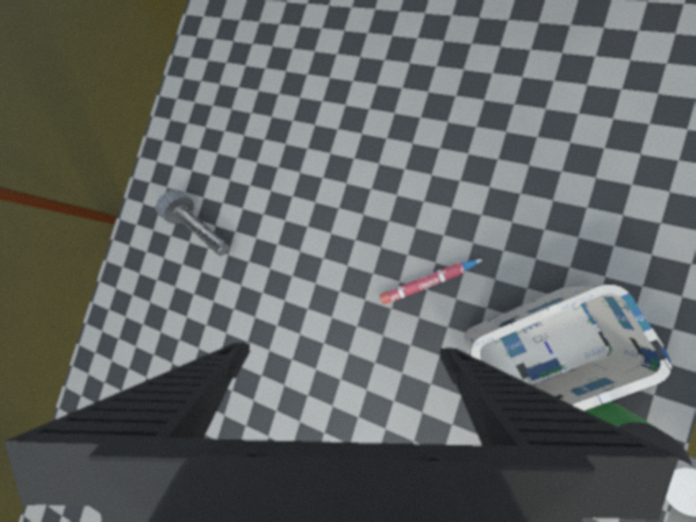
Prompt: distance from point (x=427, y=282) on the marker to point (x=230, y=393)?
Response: 311 millimetres

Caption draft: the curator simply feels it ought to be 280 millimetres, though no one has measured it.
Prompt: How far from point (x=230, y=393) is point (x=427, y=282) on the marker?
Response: 311 millimetres

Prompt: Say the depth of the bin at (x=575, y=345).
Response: 361 millimetres

